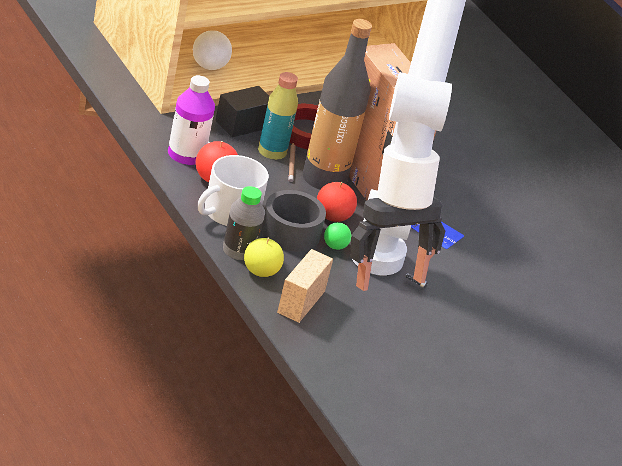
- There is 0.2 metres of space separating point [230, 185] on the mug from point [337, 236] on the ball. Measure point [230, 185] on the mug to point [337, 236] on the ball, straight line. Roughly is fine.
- 0.2 metres
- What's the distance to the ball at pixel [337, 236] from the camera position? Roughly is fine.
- roughly 2.8 metres
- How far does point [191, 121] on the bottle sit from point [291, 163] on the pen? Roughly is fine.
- roughly 0.2 metres
